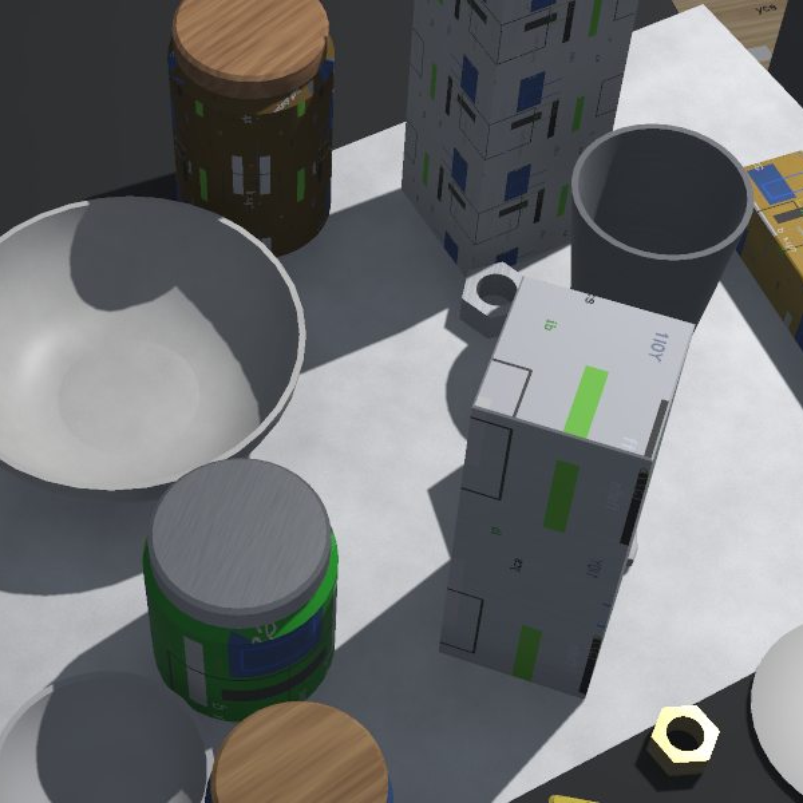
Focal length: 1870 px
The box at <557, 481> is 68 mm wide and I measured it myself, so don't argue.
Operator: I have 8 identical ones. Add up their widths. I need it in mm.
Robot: It works out to 544 mm.
